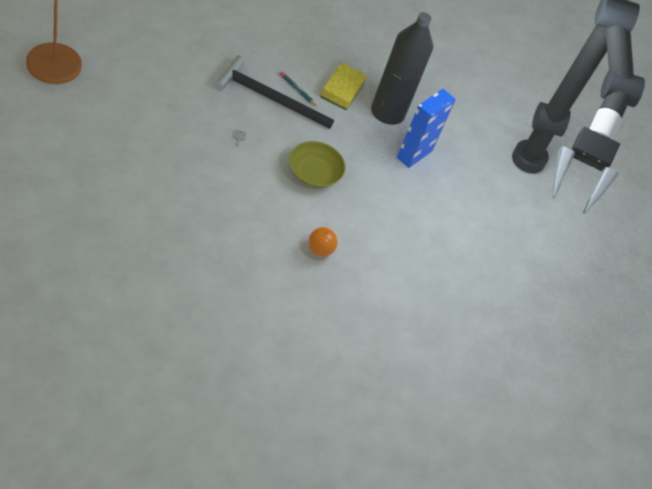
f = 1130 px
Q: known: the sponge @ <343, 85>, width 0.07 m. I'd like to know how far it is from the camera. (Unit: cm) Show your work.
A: Real size ≈ 7.0 cm (given)
Opposite edges: (330, 77), (356, 95)
Size in the image = √((356 - 330)² + (95 - 77)²) = 32 px
Depth = focal length × real size / size in the image = 1130 × 7.0 / 32 = 247.2 cm
